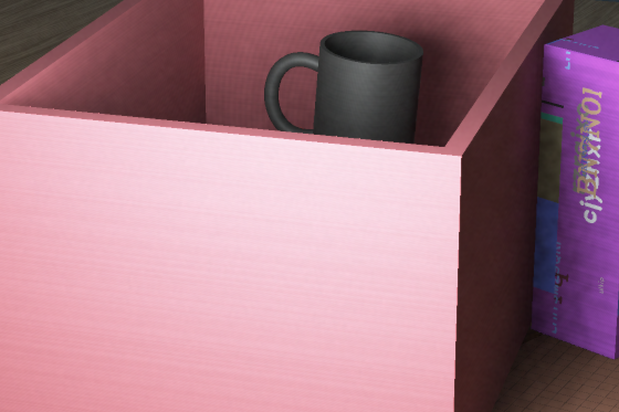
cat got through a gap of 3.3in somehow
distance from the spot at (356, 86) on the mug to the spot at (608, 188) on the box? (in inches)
7.3
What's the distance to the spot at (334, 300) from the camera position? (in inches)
45.1
